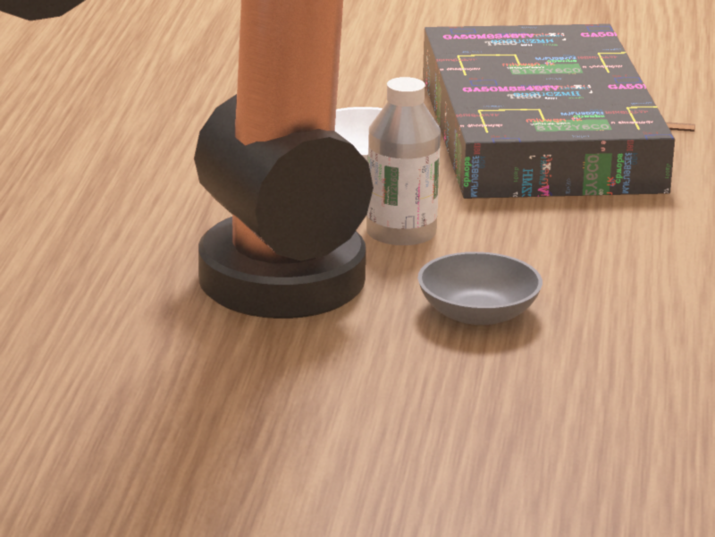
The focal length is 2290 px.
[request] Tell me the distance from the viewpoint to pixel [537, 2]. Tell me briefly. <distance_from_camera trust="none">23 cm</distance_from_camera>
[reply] Somewhere near 238 cm.
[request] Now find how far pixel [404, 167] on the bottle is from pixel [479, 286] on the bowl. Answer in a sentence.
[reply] They're about 12 cm apart.
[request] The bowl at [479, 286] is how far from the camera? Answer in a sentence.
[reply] The bowl at [479, 286] sits about 178 cm away.
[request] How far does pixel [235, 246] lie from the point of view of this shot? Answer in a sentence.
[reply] It's roughly 176 cm from the lens.
